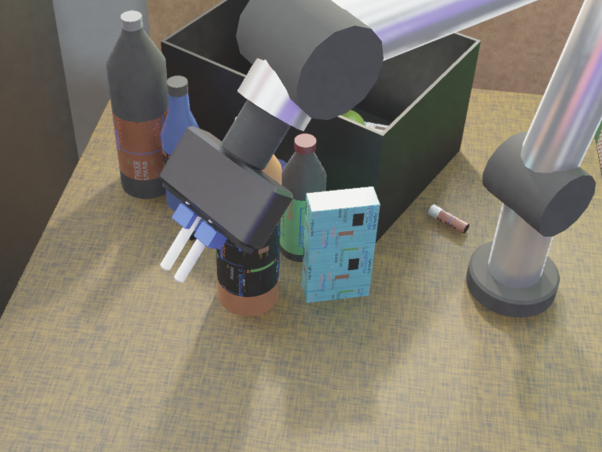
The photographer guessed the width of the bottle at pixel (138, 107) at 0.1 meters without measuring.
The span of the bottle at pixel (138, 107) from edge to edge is 0.09 meters.
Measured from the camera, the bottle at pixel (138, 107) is 1.34 meters away.
